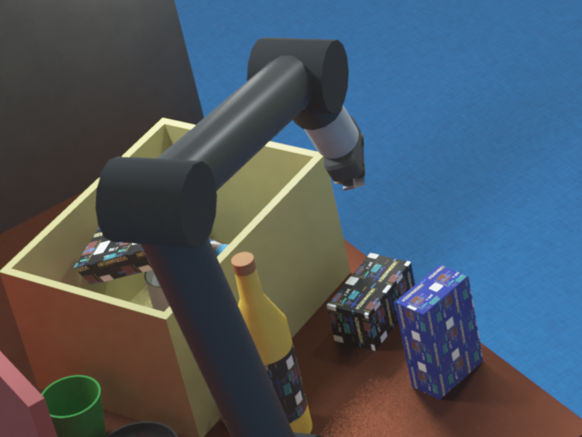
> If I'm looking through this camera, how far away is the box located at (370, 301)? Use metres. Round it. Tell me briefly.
I'd say 3 meters.
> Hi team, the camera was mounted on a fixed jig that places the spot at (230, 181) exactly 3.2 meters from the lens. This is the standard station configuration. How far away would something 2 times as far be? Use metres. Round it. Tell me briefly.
It works out to 6.4 meters.
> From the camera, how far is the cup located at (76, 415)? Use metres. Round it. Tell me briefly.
2.9 meters from the camera.
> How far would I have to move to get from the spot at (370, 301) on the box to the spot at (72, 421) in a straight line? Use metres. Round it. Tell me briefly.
It comes to 0.5 meters.
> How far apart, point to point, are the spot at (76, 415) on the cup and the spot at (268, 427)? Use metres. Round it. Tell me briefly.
Straight line: 0.5 meters.
